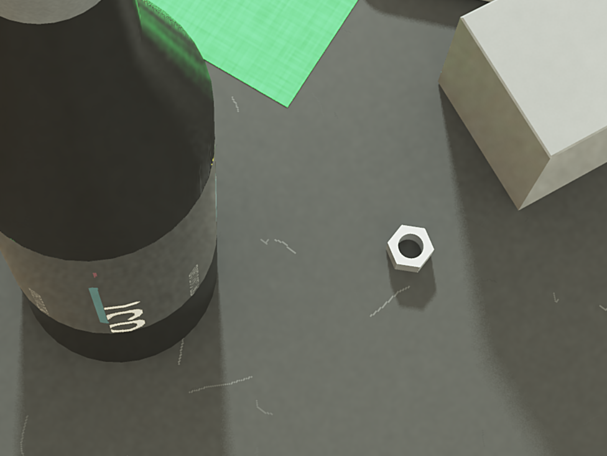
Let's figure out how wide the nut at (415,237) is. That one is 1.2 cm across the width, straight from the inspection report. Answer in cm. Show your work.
Real span ~ 1.2 cm, as given
There's nothing to calculate: the width is 1.2 cm.
